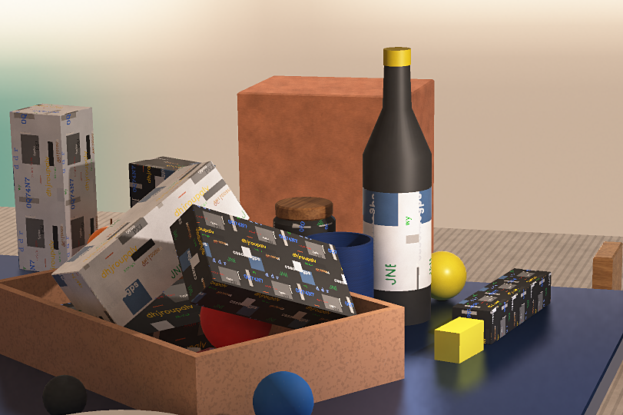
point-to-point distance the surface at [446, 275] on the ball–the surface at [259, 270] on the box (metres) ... 0.39
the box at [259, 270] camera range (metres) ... 1.83
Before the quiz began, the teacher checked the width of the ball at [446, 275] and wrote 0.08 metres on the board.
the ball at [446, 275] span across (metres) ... 0.08
